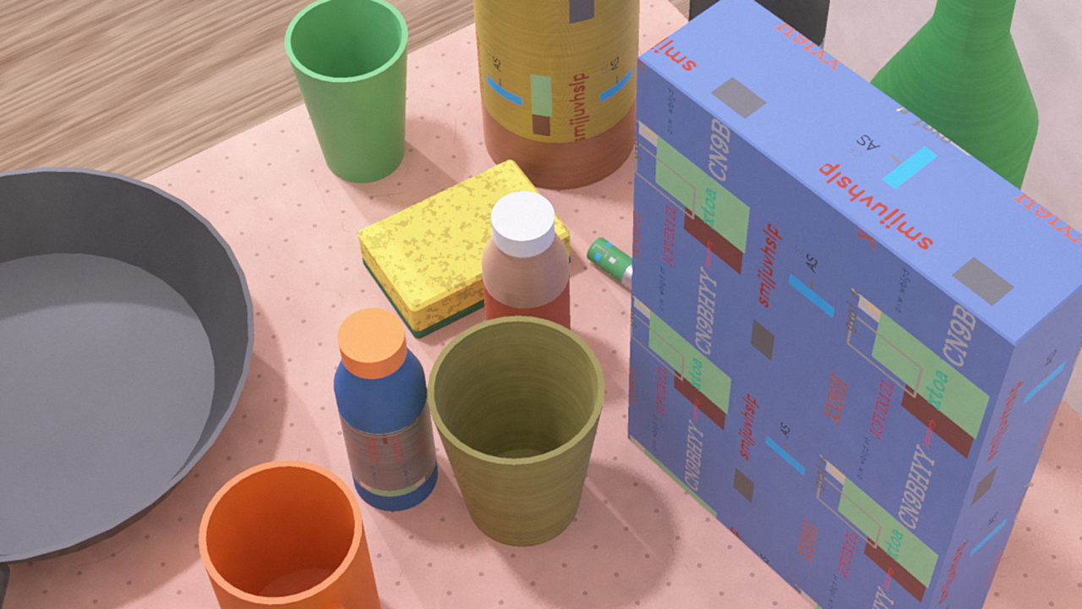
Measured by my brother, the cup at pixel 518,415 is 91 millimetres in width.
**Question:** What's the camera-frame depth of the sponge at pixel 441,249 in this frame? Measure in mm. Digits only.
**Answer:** 1148

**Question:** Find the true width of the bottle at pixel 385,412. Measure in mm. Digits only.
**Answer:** 50

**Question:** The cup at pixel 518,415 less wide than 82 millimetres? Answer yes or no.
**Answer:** No

